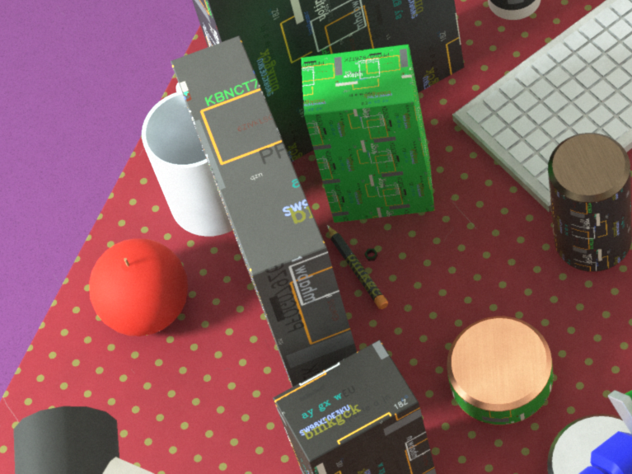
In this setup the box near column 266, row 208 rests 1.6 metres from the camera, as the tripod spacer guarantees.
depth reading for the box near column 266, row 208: 1.6 metres.
